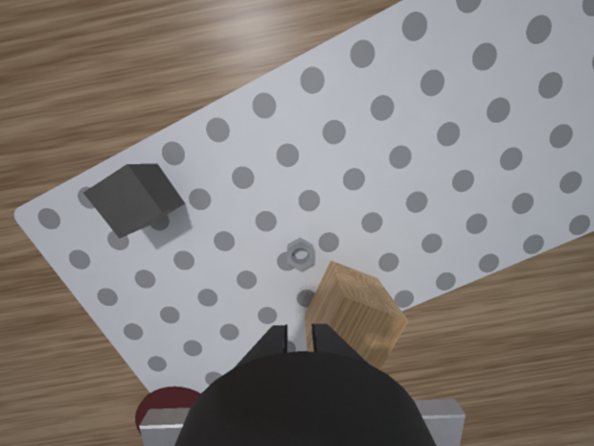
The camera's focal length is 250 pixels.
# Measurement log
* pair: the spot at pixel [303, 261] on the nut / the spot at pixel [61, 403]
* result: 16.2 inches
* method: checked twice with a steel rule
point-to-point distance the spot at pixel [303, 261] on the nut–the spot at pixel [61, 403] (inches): 16.2
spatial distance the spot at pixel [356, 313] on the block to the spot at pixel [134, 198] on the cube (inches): 9.2
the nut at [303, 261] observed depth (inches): 11.7
